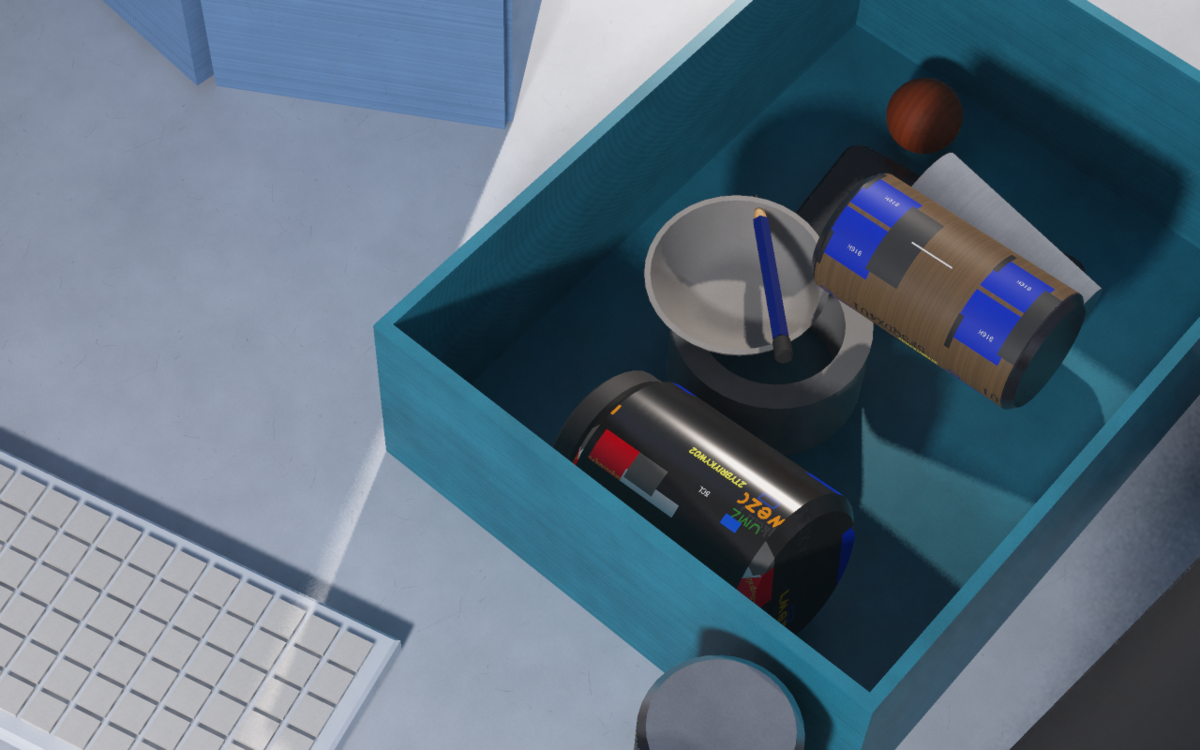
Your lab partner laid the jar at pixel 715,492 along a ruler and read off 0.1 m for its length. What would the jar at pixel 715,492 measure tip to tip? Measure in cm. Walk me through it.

Actual size = 10.0 cm (given)
No estimate is needed, so the answer is 10.0 cm.
